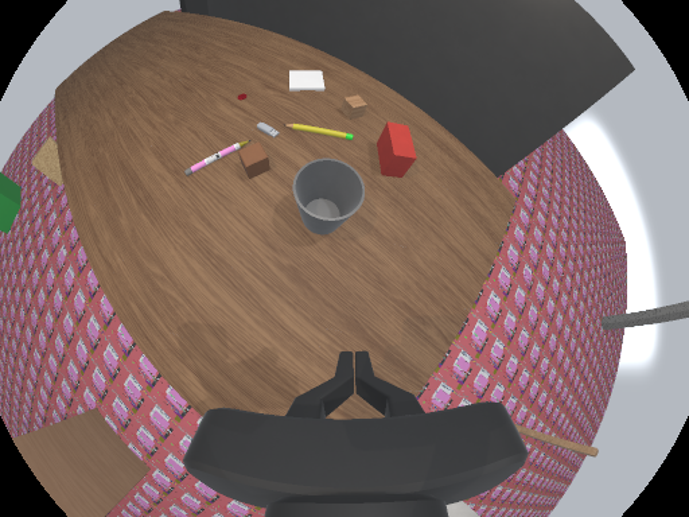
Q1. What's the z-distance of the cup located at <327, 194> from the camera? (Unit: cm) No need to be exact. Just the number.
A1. 32

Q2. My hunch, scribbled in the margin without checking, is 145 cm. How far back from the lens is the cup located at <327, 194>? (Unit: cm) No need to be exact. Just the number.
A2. 32

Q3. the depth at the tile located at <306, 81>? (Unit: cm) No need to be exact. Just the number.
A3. 38

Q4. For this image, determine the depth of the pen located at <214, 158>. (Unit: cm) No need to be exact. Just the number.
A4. 31

